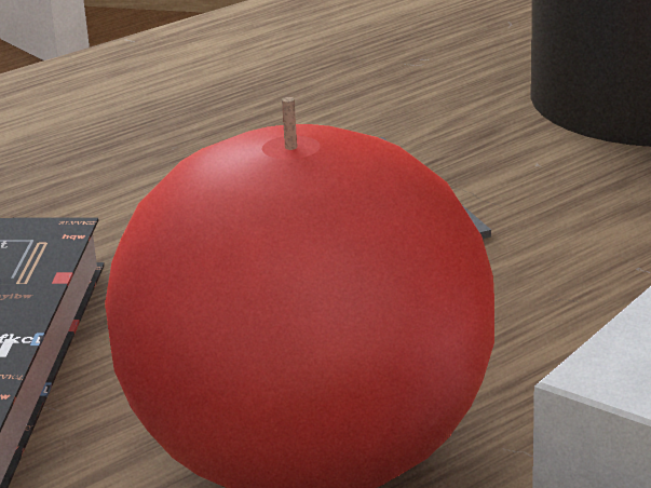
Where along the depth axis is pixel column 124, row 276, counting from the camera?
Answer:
Approximately 317 mm
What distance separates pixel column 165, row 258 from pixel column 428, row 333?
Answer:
Approximately 52 mm
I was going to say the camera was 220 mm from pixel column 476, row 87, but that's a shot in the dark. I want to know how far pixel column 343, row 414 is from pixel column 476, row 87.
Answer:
Approximately 257 mm
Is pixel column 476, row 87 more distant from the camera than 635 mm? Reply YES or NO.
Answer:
NO
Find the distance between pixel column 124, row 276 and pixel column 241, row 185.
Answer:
Approximately 30 mm
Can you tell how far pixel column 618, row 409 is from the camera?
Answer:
Approximately 278 mm
